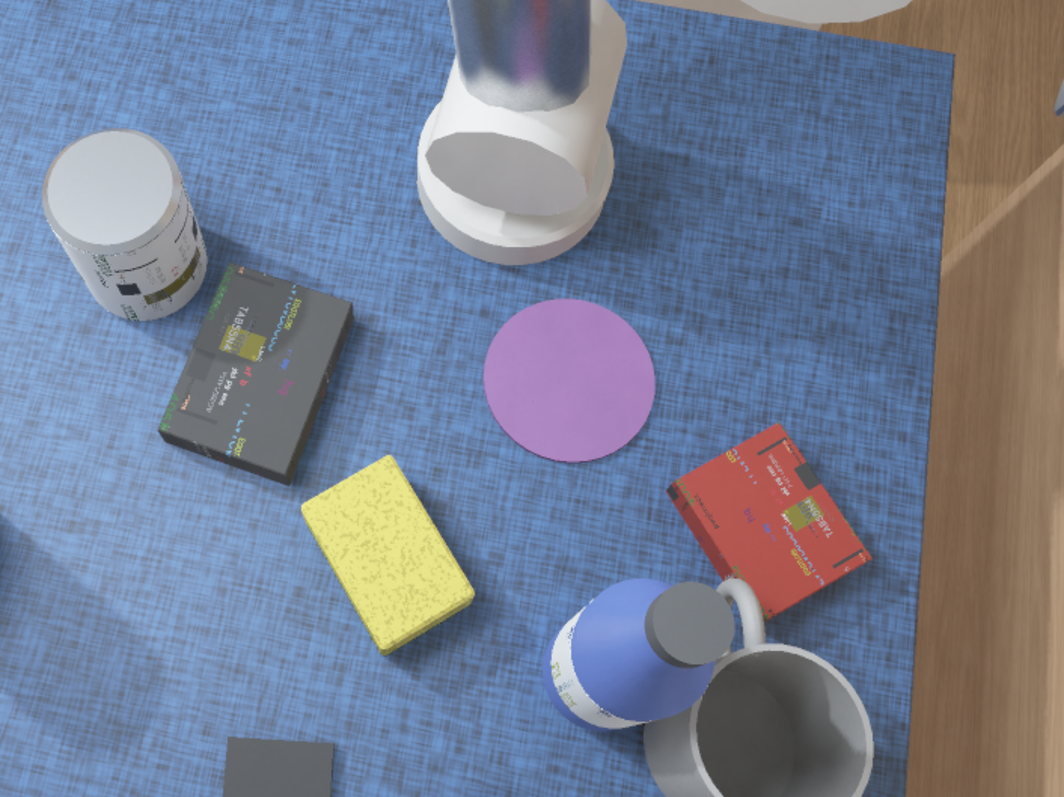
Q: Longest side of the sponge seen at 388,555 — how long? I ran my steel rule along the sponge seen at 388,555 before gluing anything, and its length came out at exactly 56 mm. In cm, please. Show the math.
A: Physical span ≈ 5.6 cm (given)
Answer: 5.6 cm
